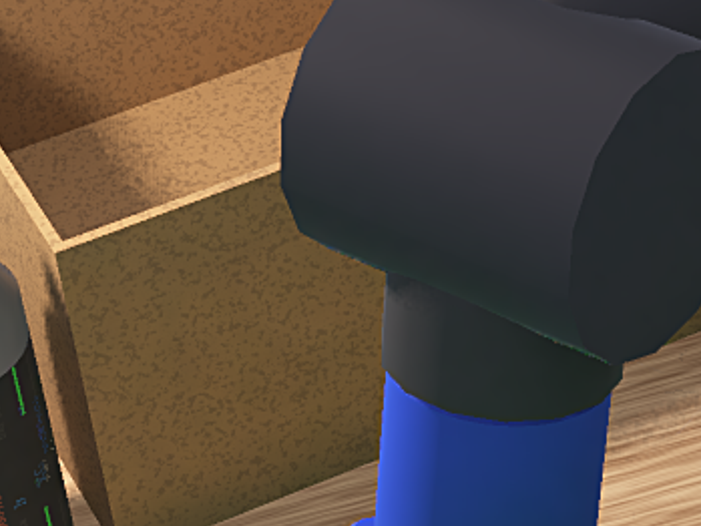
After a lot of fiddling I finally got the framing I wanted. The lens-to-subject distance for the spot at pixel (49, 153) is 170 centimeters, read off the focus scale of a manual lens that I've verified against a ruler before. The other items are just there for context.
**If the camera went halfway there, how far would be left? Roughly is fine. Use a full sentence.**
That would be 85 centimeters.

